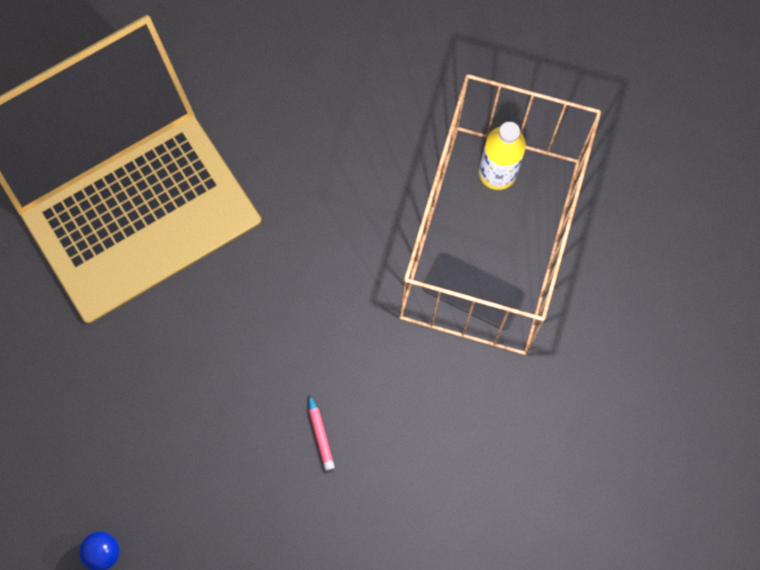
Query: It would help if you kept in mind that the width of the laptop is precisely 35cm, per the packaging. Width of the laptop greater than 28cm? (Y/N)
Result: Y.
